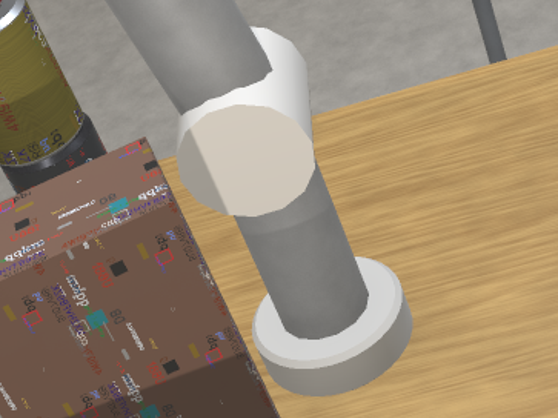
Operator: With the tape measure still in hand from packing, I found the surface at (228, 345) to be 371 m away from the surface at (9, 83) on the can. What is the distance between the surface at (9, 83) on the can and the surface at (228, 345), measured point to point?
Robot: I think there's been a mix-up: it looks like 371 mm, not 371 m.
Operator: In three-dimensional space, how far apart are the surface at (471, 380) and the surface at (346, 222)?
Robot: 210 mm.
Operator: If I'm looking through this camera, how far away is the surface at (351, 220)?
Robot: 1082 mm.
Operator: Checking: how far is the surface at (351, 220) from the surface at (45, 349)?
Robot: 474 mm.
